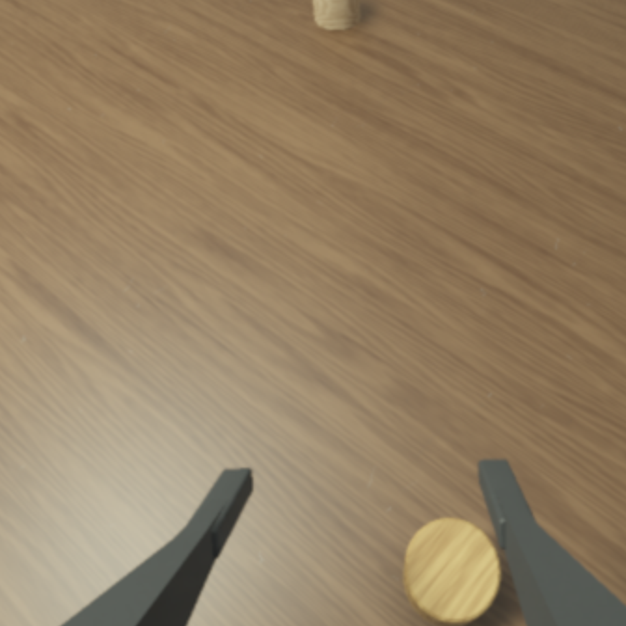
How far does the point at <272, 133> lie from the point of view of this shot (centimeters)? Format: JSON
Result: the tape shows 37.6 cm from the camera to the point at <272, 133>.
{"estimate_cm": 37.6}

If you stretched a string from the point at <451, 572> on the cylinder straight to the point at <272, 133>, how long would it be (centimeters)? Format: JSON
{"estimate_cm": 27.6}

